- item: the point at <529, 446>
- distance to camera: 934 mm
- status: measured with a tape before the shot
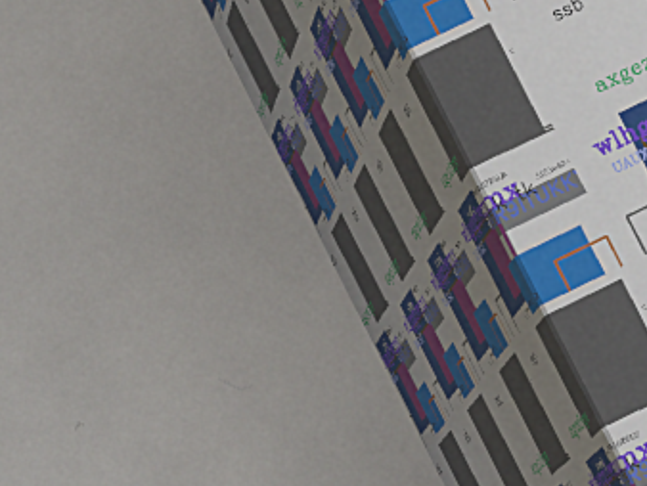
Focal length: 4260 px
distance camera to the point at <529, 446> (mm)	934
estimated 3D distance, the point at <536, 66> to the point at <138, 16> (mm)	230
